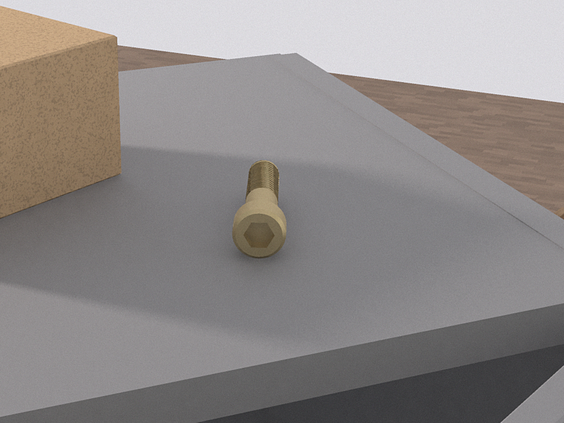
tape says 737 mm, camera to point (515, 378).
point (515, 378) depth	737 mm
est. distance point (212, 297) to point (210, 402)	70 mm
